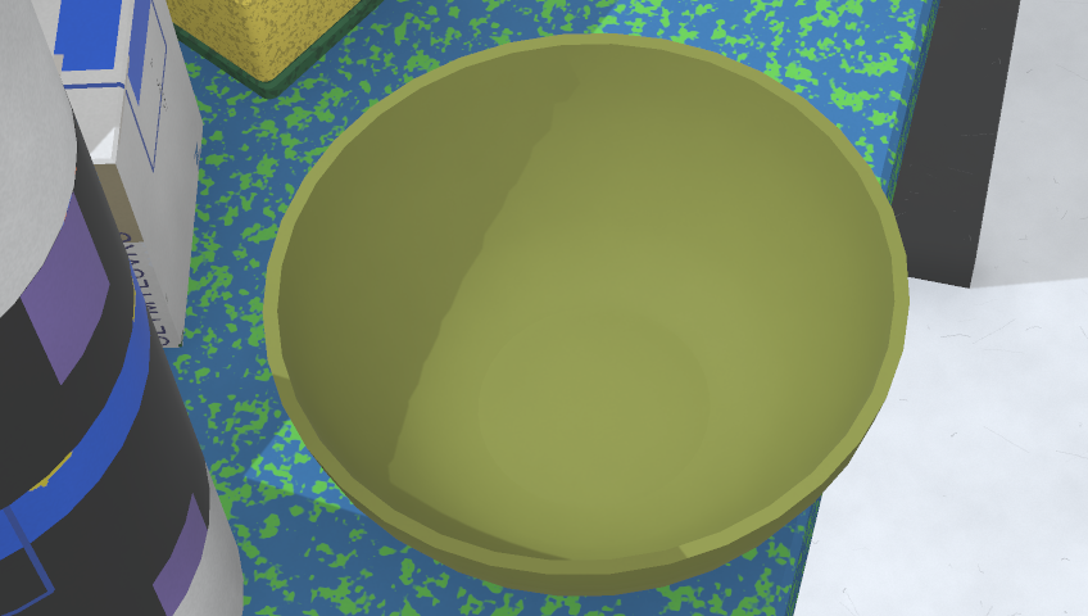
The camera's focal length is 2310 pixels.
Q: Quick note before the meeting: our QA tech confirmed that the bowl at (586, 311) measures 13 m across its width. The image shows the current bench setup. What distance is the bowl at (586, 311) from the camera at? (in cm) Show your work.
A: 13 m can't be right, so I'll go by the picture.
Physical span ≈ 13.0 cm
Edges: (316, 163), (853, 453)
Apparent span = sqrt((853 - 316)^2 + (453 - 163)^2) = 610 px
Distance from the camera = focal length * physical span / apparent span = 2310 * 13.0 / 610 = 49.2 cm
